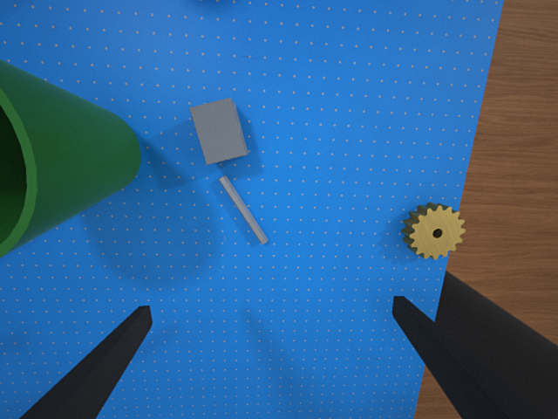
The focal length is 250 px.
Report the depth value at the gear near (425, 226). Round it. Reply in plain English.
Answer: Around 0.17 m.
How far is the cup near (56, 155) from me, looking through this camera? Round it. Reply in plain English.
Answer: The camera is 0.08 m from the cup near (56, 155).
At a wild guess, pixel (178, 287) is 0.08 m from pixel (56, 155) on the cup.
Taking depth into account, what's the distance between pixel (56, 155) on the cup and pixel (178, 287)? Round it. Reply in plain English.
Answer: Close to 0.13 m.
